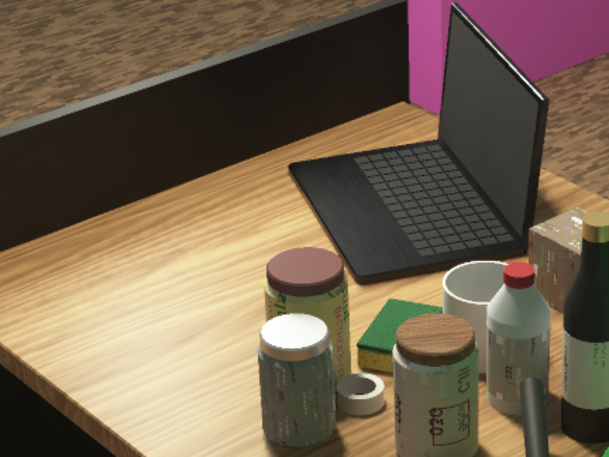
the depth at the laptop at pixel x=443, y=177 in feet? 7.6
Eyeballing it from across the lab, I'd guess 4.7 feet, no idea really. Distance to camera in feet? 7.6
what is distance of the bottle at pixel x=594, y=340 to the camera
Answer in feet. 5.8
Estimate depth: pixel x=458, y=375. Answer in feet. 5.8
